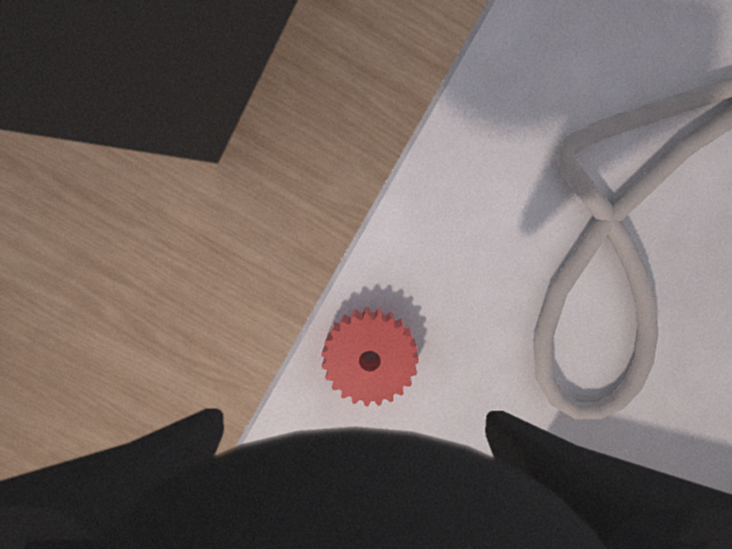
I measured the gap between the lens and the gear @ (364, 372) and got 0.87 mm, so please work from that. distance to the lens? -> 0.87 mm can't be right. It looks like about 161 mm.
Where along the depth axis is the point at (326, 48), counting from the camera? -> 959 mm
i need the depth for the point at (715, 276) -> 160 mm
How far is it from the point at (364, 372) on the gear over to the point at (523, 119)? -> 104 mm
